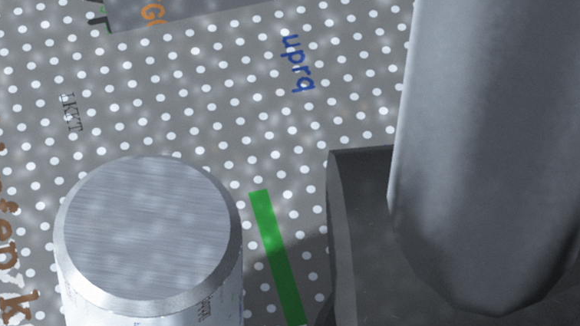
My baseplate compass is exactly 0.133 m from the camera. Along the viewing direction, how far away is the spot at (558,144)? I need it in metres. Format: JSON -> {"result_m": 0.563}
